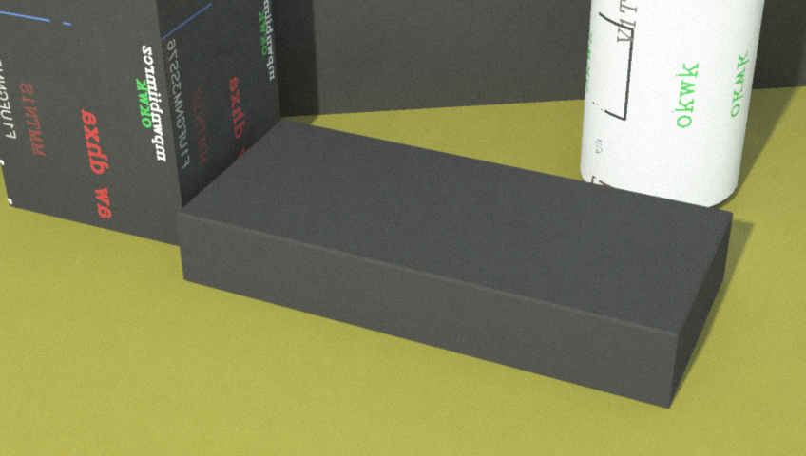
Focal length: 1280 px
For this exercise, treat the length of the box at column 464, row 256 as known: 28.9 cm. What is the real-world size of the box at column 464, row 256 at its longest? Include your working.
True span ≈ 28.9 cm, as given
No estimate is needed, so the answer is 28.9 cm.
